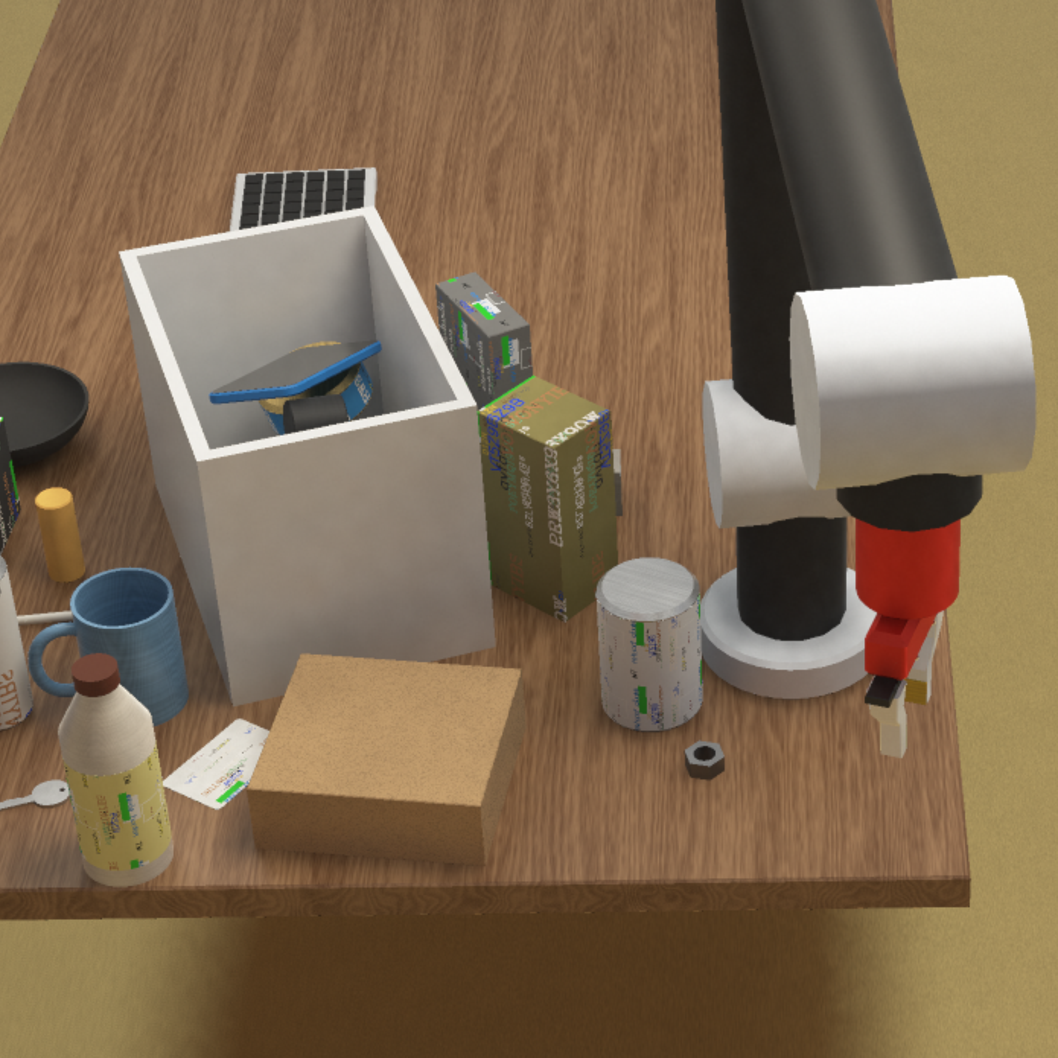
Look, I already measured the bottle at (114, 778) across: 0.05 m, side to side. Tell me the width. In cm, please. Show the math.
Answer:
Actual size = 5.0 cm (your figure)
There's nothing to calculate: the width is 5.0 cm.
